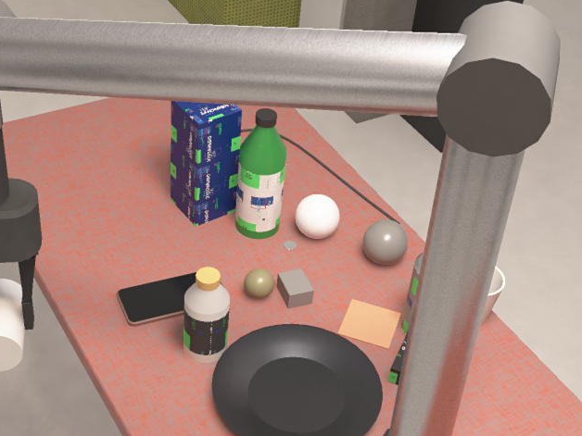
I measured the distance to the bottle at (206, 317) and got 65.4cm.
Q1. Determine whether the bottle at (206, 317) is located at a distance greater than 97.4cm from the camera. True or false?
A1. false

